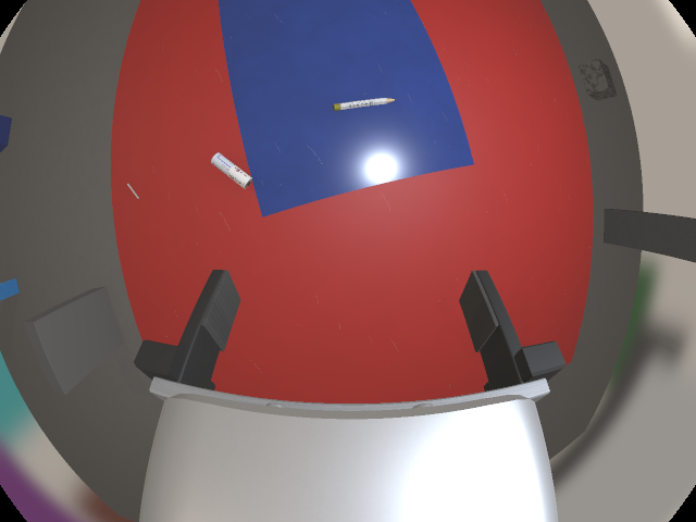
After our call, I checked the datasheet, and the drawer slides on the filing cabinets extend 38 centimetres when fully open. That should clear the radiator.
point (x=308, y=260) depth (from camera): 36.7 centimetres
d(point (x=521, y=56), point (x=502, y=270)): 49.6 centimetres
